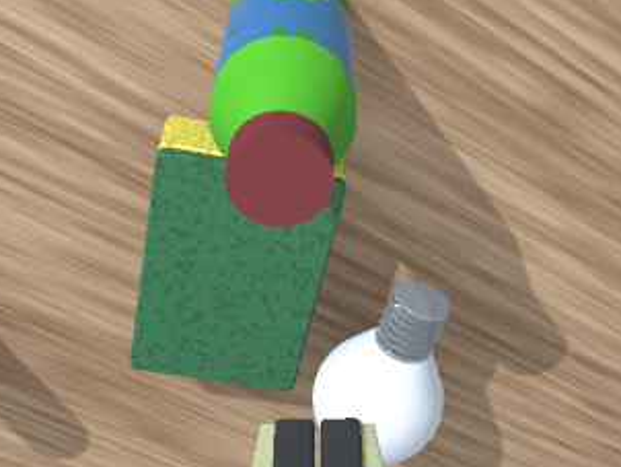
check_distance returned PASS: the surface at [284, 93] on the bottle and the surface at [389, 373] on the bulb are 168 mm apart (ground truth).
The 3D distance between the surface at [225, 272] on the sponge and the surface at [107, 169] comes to 66 mm.
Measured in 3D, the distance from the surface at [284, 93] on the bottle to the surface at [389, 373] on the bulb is 168 mm.
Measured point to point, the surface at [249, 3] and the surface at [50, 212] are 144 mm apart.
